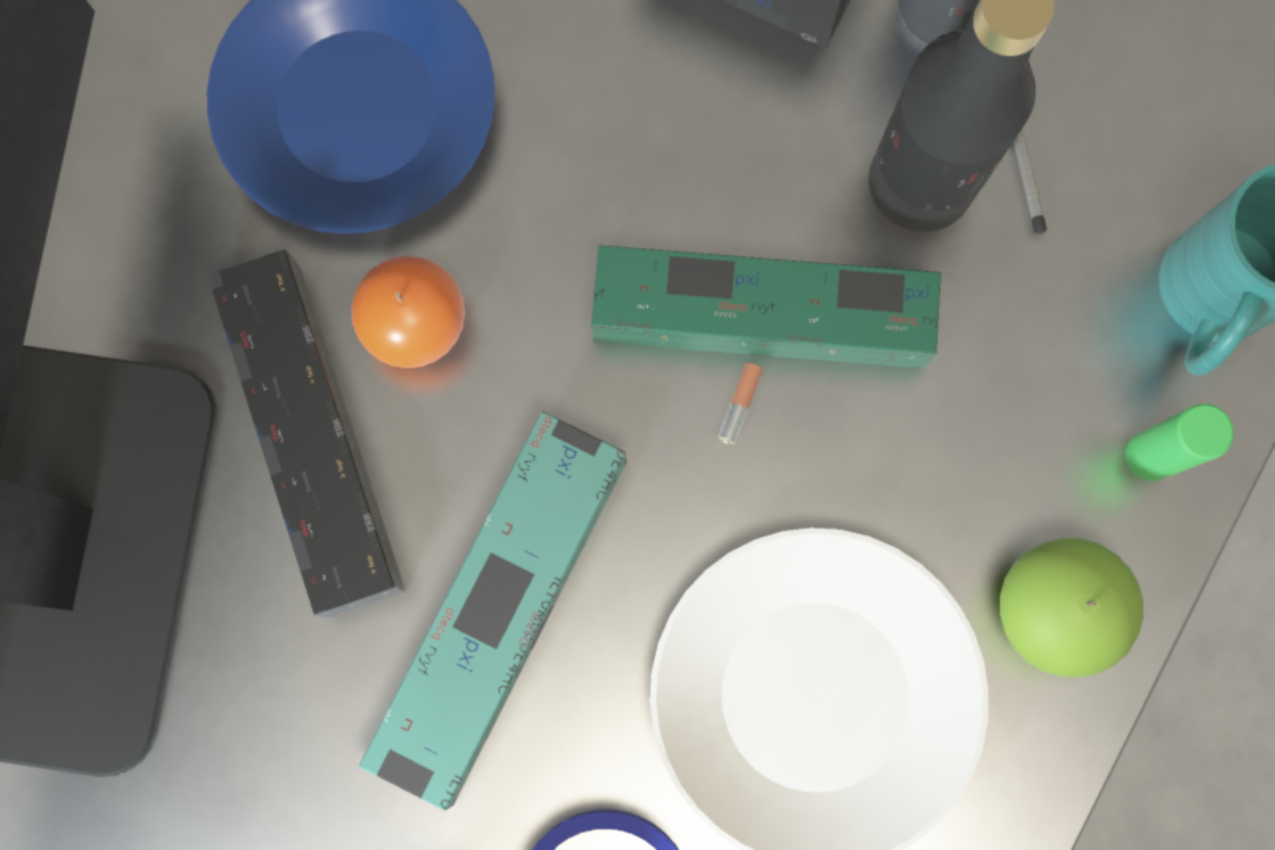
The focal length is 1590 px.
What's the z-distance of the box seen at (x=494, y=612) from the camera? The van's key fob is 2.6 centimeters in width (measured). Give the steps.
Physical span ≈ 5.1 cm
Opposite edges: (451, 589), (540, 634)
Span in pixels = √((540 − 451)² + (634 − 589)²) = 100 px
Distance = focal length × physical span / span in pixels = 1590 × 5.1 / 100 = 81.1 cm
